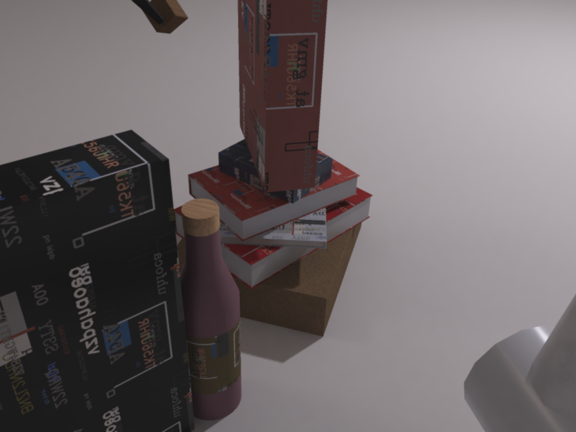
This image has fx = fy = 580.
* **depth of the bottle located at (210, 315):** 49.5cm
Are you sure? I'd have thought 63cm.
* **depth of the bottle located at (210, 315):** 49.5cm
